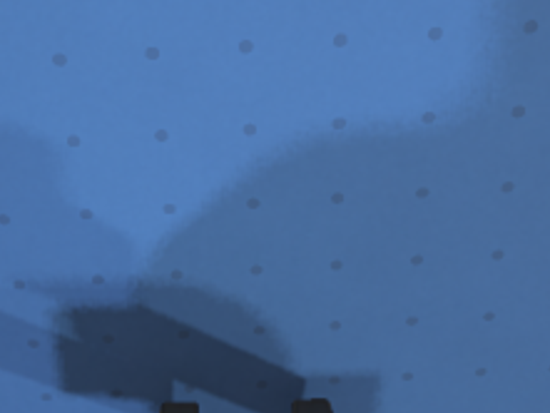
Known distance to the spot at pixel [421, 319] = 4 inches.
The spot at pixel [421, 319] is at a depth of 4 inches.
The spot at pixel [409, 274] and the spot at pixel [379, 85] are 1 inch apart.
